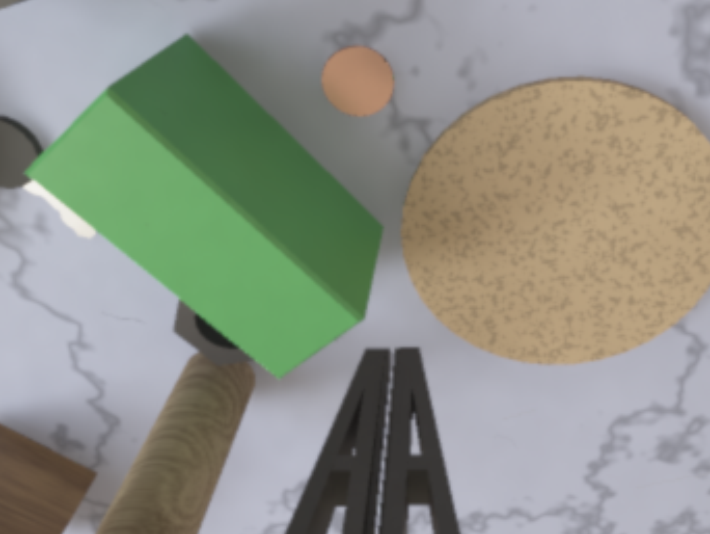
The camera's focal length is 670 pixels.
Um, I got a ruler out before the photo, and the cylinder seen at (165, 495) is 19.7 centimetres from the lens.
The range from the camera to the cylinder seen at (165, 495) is 19.7 centimetres.
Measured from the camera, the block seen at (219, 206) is 15.7 centimetres away.
